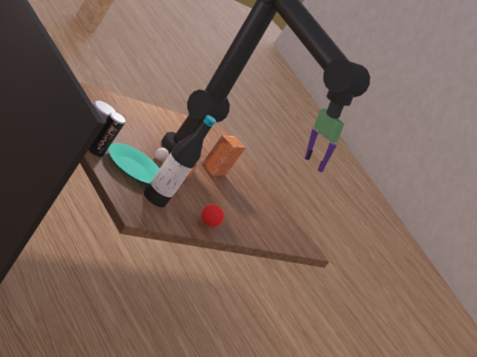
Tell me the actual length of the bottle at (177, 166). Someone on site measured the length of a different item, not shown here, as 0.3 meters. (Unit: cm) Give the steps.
Depth ~ 243.1 cm
Opposite edges: (152, 202), (212, 117)
Span in the image = sqrt((212 - 152)**2 + (202 - 117)**2) = 104 px
Focal length ~ 860 px
True span = depth * span in the image / focal length = 243.1 * 104 / 860 = 29.4 cm
